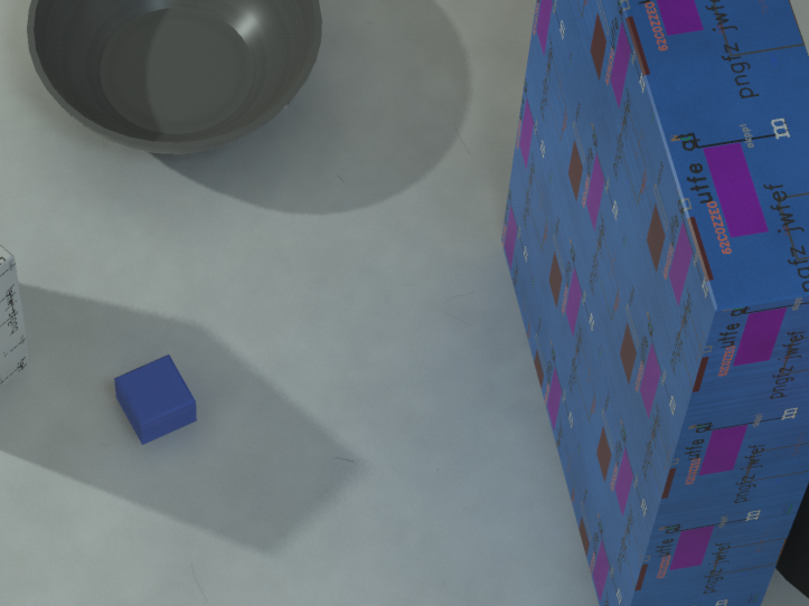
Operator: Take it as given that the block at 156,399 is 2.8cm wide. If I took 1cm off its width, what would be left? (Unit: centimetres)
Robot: Going by the figure you gave, it's 1.8cm.
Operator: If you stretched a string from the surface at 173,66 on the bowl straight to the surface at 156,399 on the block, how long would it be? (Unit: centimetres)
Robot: 17.9cm
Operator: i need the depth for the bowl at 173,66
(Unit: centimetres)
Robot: The depth is 125.2cm.
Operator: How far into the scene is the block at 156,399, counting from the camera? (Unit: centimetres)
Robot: 115.5cm from the camera.
